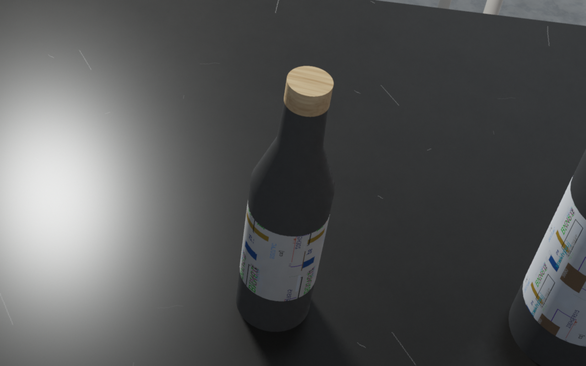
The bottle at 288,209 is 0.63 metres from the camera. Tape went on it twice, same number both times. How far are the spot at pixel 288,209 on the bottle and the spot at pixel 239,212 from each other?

0.19 metres.

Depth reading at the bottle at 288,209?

0.63 metres.

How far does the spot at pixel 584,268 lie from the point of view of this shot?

0.66 metres.

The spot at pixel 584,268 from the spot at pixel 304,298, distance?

0.21 metres.

